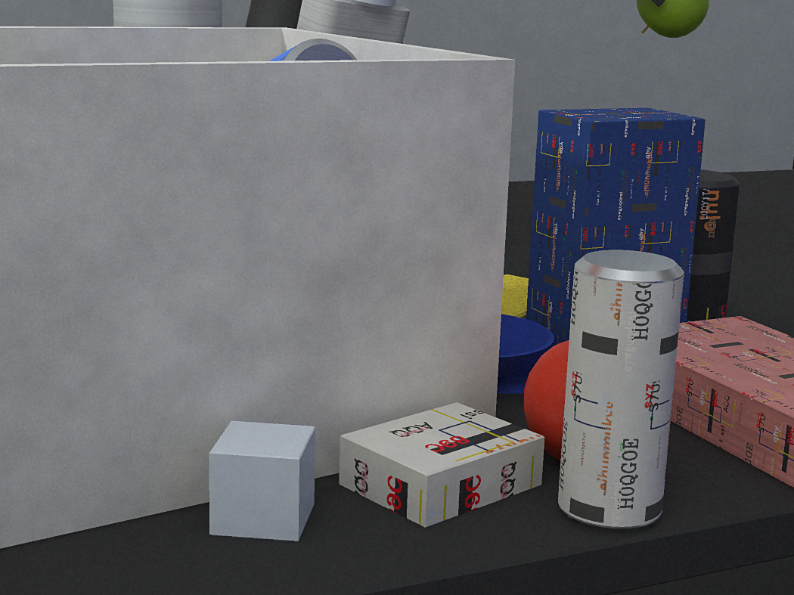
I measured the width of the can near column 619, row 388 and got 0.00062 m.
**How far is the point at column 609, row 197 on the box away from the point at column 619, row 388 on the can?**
0.259 m

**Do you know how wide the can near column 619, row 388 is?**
I think there's been a mix-up: it looks like 0.051 m, not 0.00062 m.

